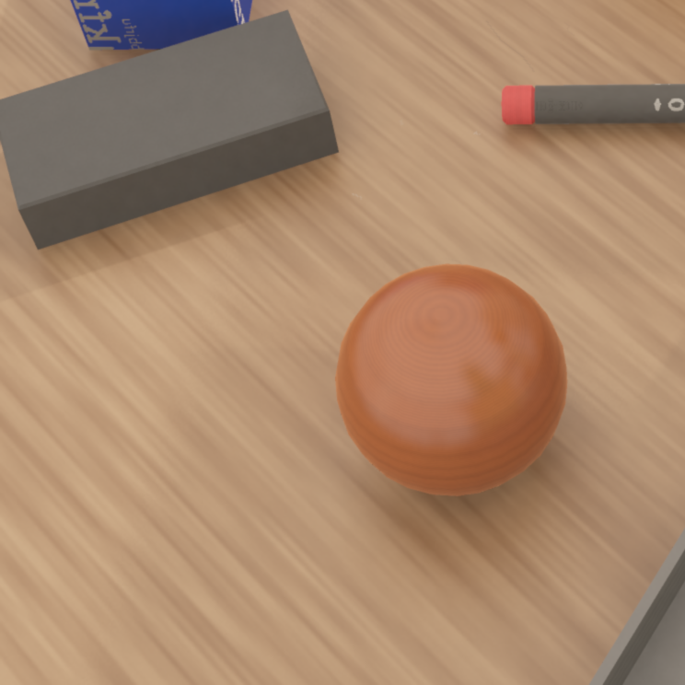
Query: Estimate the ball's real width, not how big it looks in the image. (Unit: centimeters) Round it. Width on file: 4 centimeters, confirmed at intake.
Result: 4
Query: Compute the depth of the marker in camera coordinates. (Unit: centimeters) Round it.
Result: 35
